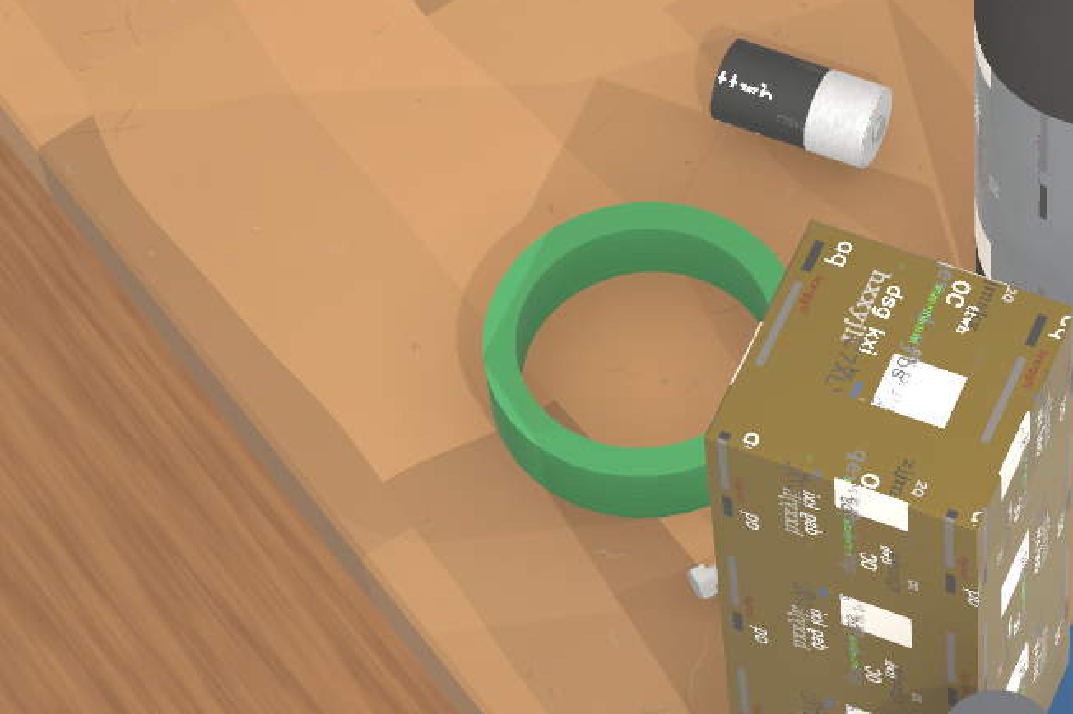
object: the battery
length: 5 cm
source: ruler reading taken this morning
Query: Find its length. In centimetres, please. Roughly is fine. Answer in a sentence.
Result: The longest visible dimension of the battery is 5 cm.
